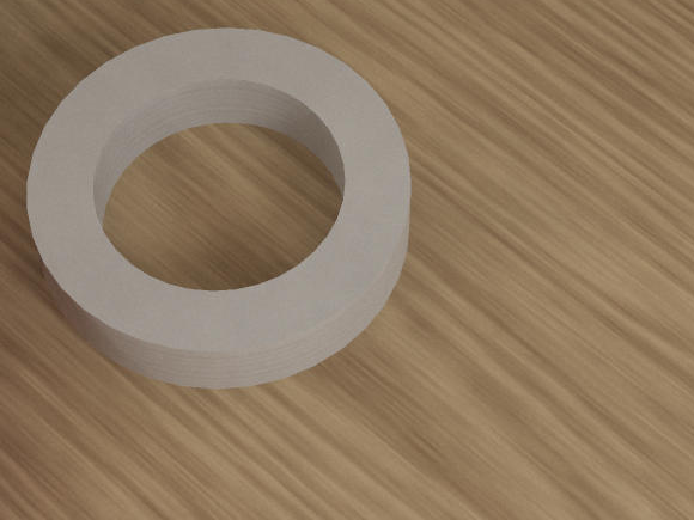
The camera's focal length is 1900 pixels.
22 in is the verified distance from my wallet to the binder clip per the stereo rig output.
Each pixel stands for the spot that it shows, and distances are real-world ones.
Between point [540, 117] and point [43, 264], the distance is 7 in.
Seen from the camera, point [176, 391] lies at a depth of 22 in.
